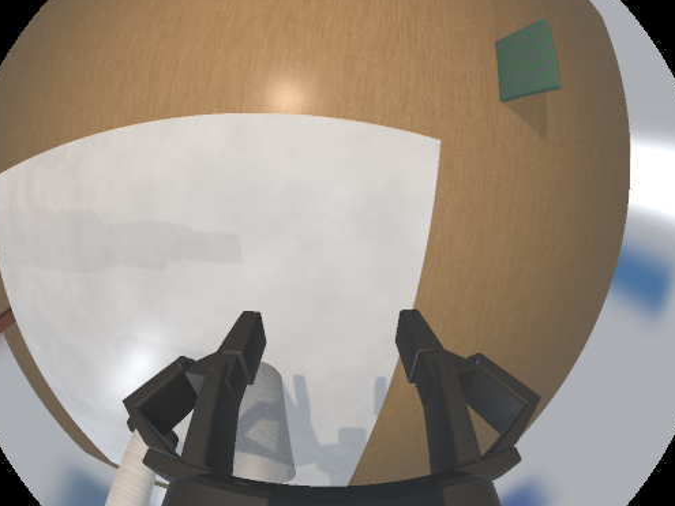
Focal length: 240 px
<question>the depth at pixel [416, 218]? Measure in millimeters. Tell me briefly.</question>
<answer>In camera coordinates, pixel [416, 218] has a depth of 189 millimeters.</answer>
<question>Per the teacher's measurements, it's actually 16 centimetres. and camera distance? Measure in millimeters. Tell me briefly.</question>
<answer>The camera is separated from pixel [416, 218] by 160 millimeters.</answer>
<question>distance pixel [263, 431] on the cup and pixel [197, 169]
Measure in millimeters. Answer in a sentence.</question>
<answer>The segment joining pixel [263, 431] on the cup and pixel [197, 169] has a length of 166 millimeters.</answer>
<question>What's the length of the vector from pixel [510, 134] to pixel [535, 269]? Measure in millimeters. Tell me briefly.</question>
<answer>Between pixel [510, 134] and pixel [535, 269], the distance is 832 millimeters.</answer>
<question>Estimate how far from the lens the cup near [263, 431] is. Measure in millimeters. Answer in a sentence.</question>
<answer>Measured from the camera, the cup near [263, 431] is 108 millimeters away.</answer>
